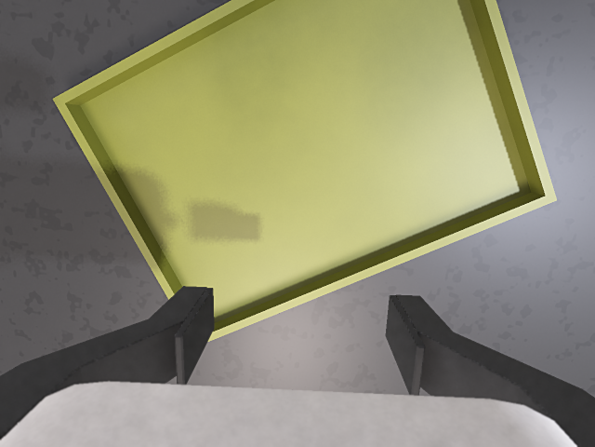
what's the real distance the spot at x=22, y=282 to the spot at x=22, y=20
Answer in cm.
about 18.3 cm
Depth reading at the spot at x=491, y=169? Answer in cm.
about 23 cm
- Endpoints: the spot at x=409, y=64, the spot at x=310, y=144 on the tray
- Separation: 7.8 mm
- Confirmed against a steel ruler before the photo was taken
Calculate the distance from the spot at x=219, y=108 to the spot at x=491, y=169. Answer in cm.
about 18.2 cm
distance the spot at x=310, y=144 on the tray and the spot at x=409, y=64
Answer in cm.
It looks closer to 7.8 cm, so I'd double-check that 7.8 mm.
